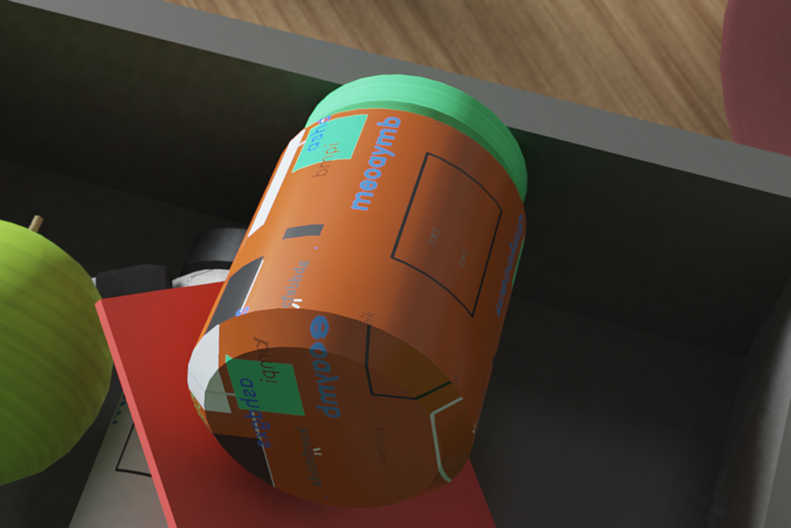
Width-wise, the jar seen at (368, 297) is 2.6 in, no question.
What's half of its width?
1.3 in.
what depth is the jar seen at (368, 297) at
~12.5 in.
